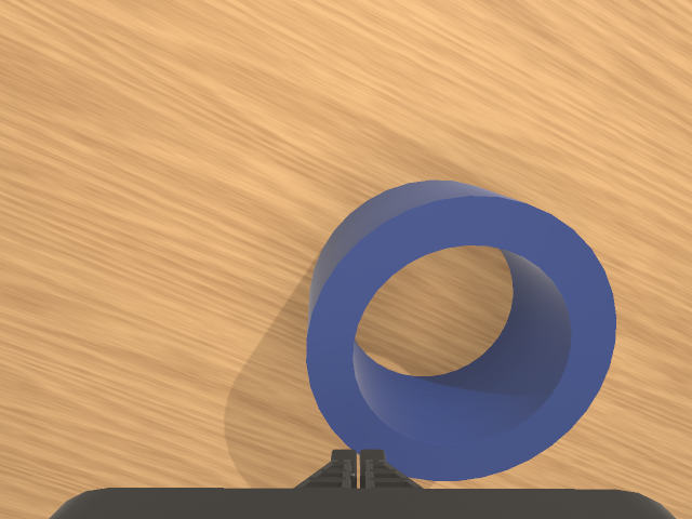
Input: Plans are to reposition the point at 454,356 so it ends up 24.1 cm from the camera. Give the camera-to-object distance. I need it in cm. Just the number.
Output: 20.6
